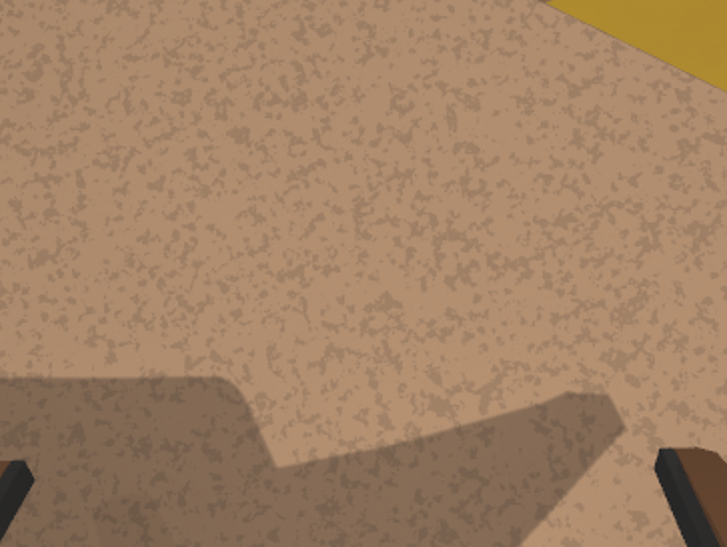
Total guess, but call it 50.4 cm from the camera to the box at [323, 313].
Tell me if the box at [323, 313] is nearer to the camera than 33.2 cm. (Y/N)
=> Y
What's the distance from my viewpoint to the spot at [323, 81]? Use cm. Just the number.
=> 13.2
